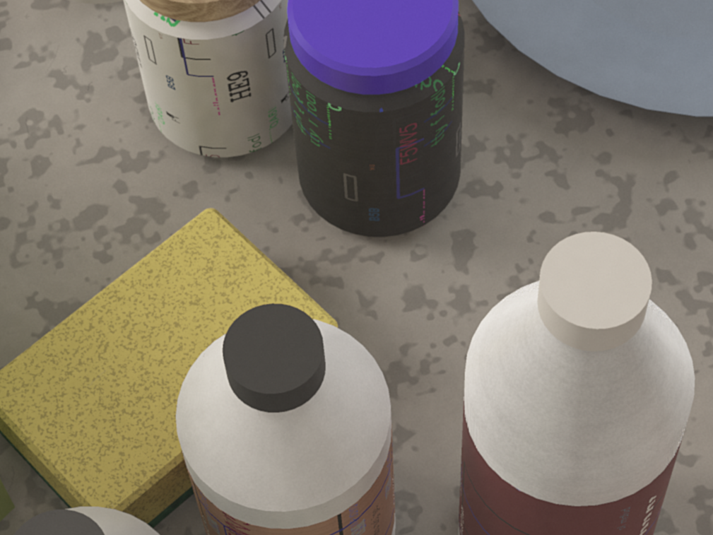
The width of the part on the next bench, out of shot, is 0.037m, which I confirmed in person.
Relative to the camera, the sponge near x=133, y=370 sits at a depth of 0.642m.
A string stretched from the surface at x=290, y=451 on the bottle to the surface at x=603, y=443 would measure 0.096m.
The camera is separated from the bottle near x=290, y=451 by 0.535m.
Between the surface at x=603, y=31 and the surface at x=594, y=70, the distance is 0.026m.
